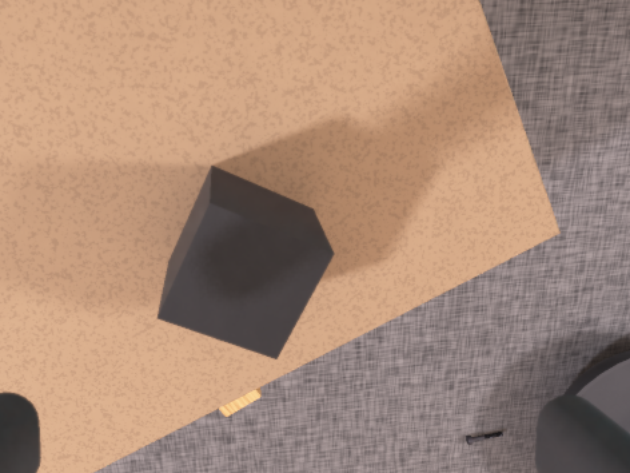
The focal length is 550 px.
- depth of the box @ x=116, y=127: 16.2 cm
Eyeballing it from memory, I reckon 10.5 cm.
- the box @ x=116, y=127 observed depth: 16.2 cm
